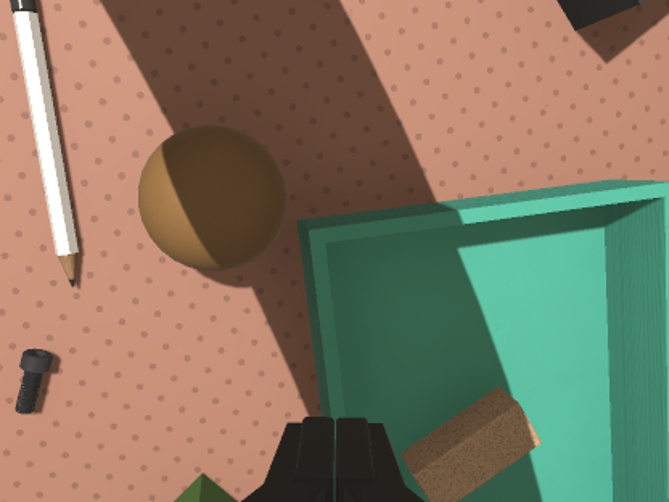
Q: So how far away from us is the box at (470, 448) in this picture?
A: The depth is 26.7cm.
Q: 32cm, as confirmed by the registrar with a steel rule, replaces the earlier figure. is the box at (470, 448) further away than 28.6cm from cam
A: Yes.
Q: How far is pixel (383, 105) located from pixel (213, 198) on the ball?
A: I get 12.5cm.
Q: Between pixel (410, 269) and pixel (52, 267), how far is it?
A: I get 19.7cm.
